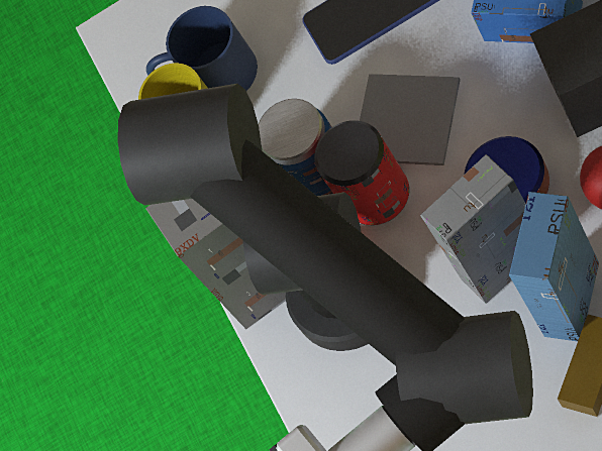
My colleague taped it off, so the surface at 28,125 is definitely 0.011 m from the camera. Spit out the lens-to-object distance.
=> Roughly 3.36 m. The 0.011 m figure must have the wrong number or unit.
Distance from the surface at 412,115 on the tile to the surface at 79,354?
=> I'd say 1.1 m.
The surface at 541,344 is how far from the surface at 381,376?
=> Looks like 0.17 m.
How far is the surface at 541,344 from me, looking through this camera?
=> I'd say 2.07 m.
